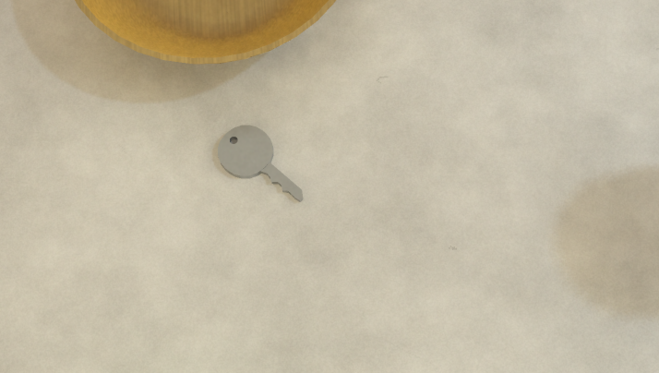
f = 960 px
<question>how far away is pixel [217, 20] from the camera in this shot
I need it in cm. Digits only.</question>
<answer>48.9</answer>
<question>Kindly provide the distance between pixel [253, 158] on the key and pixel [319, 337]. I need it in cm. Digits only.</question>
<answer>9.2</answer>
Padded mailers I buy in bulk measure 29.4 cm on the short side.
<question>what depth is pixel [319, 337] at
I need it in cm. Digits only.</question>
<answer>43.3</answer>
